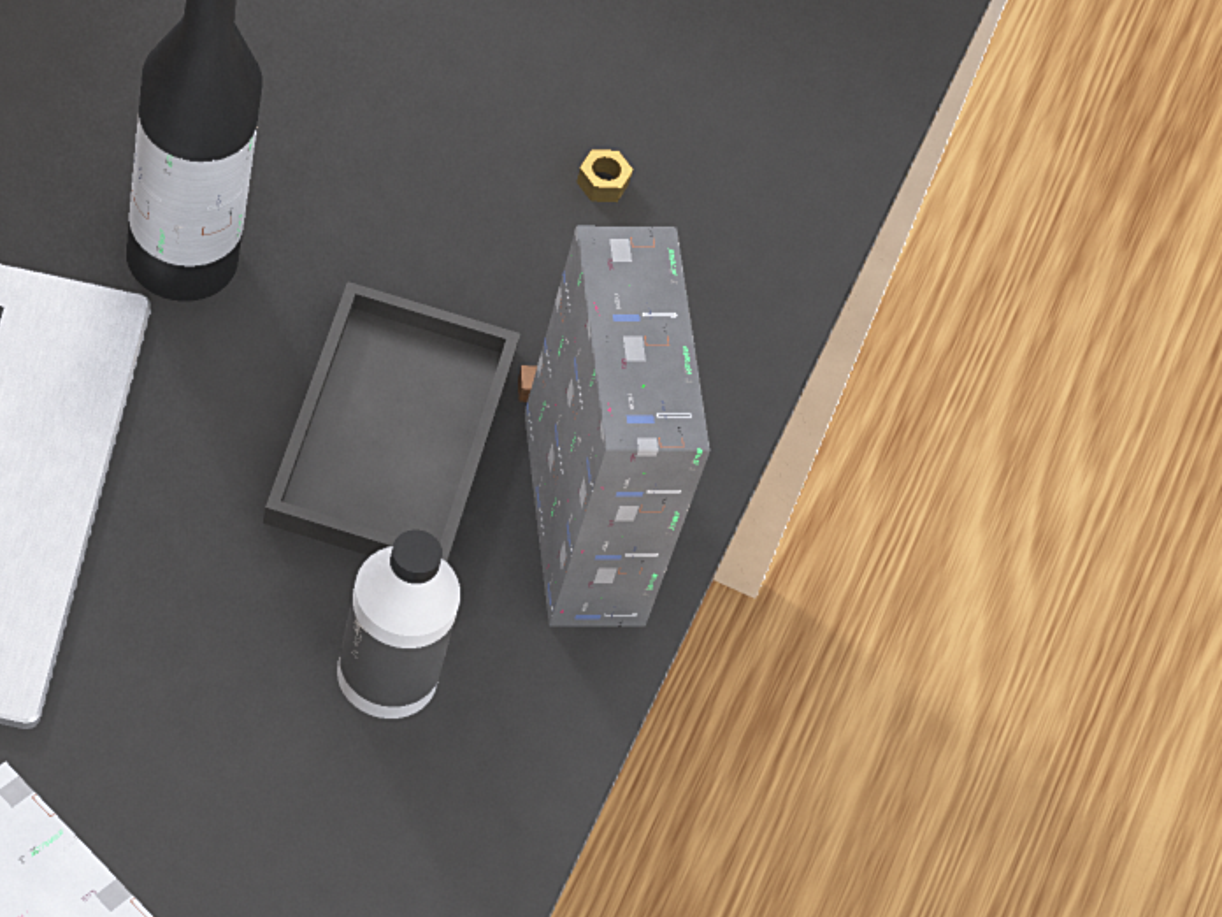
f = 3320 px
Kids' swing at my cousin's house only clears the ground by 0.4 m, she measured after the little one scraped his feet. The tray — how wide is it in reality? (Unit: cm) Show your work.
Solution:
Depth ≈ 216.8 cm
Edges: (305, 400), (479, 457)
Size in pixels = √((479 − 305)² + (457 − 400)²) = 183 px
True size = depth × size in pixels ÷ focal length = 216.8 × 183 ÷ 3320 = 12.0 cm
